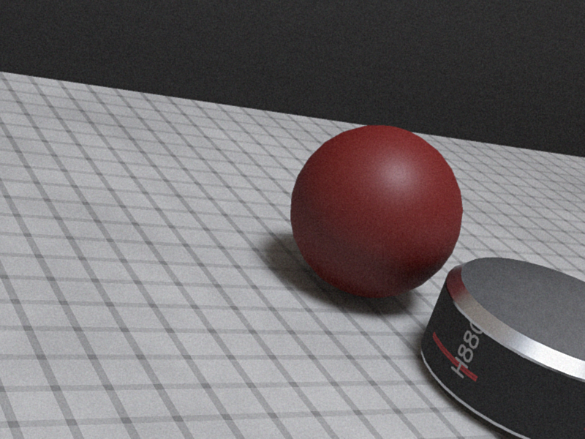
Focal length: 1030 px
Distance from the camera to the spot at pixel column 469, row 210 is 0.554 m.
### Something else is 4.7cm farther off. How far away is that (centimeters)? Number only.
60.1

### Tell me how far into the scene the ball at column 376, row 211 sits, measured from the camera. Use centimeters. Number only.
36.9

